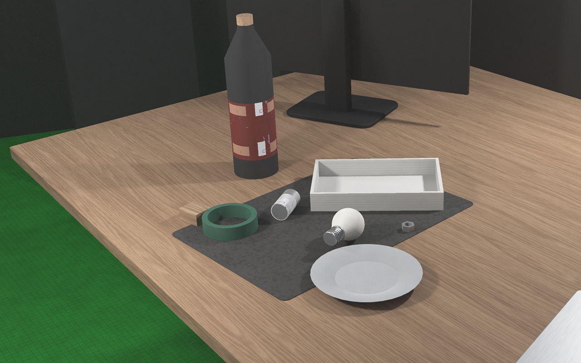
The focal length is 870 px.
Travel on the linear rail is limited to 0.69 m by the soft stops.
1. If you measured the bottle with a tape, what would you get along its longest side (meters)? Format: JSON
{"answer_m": 0.32}
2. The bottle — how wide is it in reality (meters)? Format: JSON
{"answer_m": 0.09}
